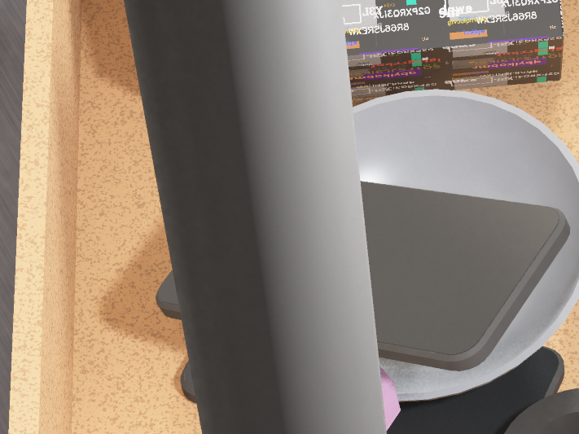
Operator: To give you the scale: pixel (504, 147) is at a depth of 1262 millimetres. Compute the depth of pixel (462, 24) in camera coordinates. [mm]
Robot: 1288 millimetres
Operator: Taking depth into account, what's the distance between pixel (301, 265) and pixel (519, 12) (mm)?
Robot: 653 millimetres
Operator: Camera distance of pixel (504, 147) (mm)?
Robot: 1262 millimetres
